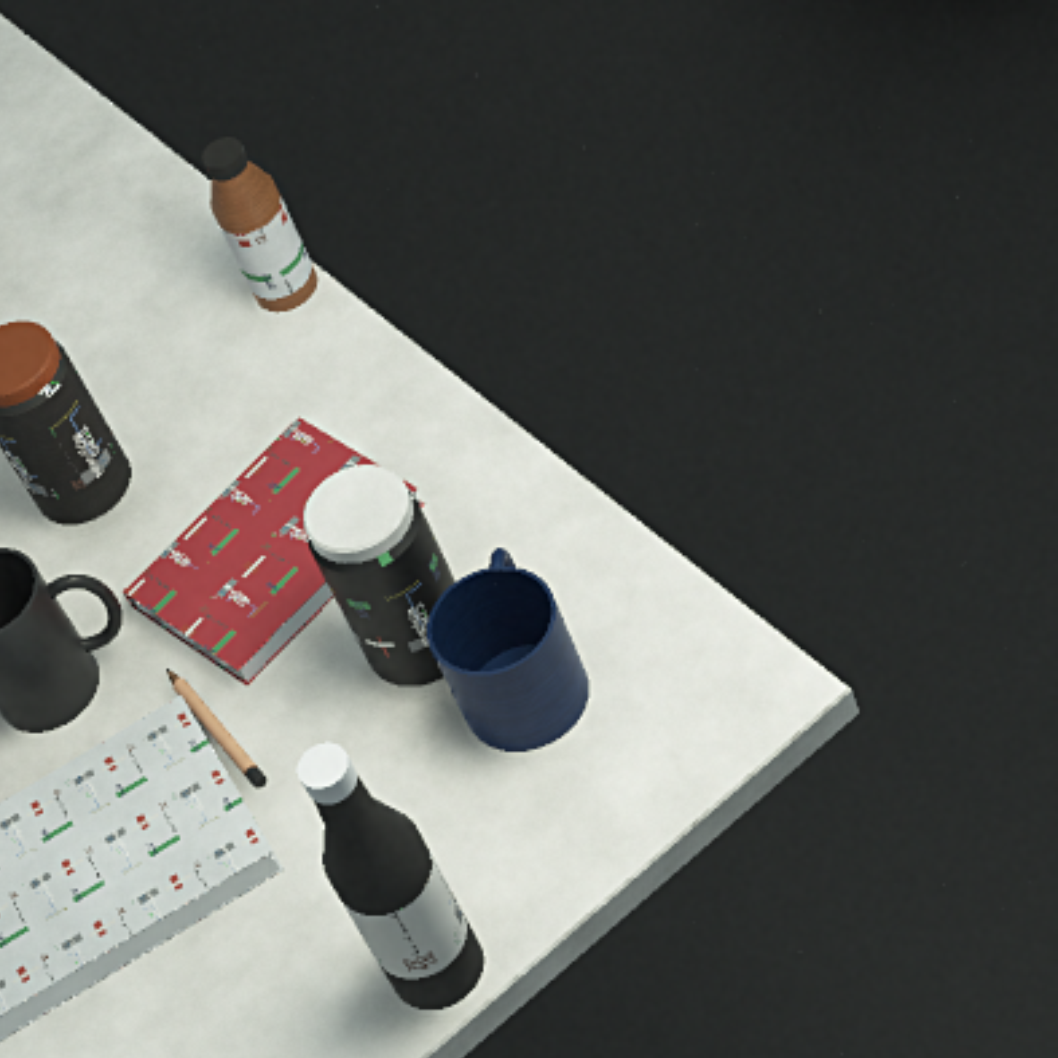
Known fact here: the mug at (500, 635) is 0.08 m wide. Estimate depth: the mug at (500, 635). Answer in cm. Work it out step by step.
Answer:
Physical span ≈ 8.0 cm (as stated)
Endpoints: (448, 683), (566, 625)
Apparent span = √((566 - 448)² + (683 - 625)²) = 131 px
Focal length ≈ 3040 px
Depth = focal length × physical span / apparent span = 3040 × 8.0 / 131 = 185.6 cm
